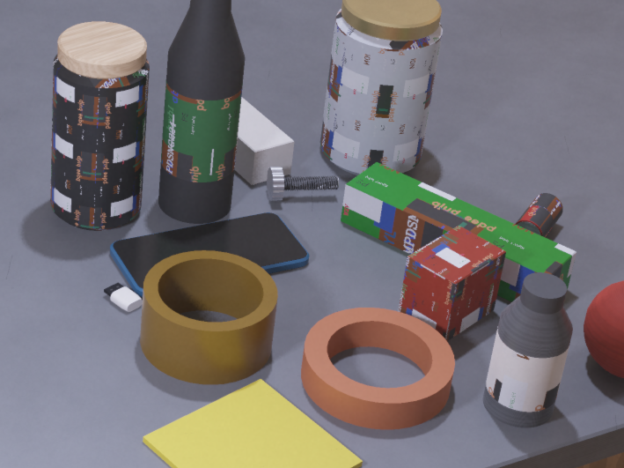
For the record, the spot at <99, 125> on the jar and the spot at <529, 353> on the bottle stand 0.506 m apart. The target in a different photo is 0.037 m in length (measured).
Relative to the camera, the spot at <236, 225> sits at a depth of 1.812 m.
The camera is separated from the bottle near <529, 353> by 1.549 m.
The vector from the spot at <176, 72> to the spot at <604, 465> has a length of 1.322 m.
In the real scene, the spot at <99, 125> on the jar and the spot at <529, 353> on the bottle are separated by 0.506 m, point to point.
